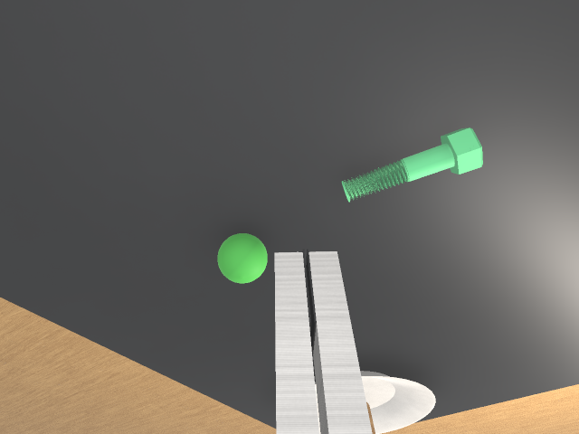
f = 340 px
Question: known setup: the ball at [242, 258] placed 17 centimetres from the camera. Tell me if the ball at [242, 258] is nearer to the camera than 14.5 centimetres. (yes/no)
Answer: No.

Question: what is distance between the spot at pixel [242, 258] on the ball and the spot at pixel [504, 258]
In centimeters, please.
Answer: 16.1

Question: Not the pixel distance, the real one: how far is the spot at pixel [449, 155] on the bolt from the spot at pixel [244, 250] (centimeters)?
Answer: 10.3

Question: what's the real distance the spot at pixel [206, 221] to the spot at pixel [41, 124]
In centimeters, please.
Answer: 8.6

